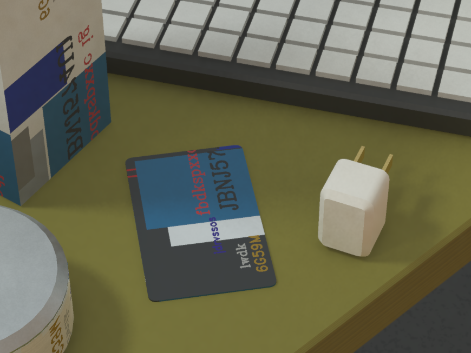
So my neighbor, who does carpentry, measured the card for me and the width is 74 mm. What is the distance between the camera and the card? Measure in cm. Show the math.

True size ~ 7.4 cm (as stated)
Edge pixels: (137, 233), (258, 212)
Size in pixels = sqrt((258 - 137)**2 + (233 - 212)**2) = 123 px
Focal length ~ 1470 px
Distance from the camera = focal length * true size / size in pixels = 1470 * 7.4 / 123 = 88.4 cm
